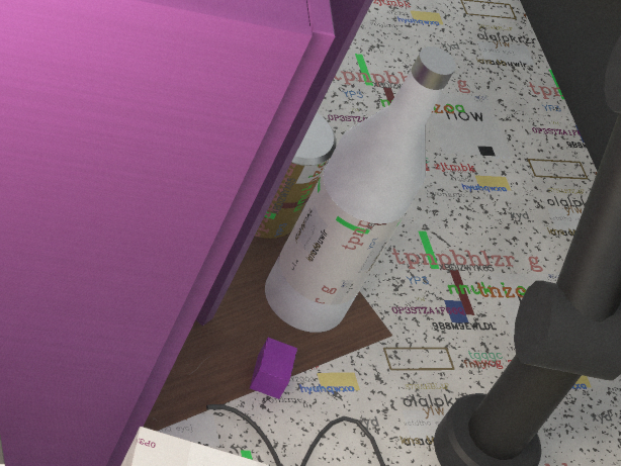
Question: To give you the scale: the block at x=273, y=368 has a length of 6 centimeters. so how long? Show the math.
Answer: Actual size ≈ 6.0 cm (your figure)
No estimate is needed, so the answer is 6.0 cm.
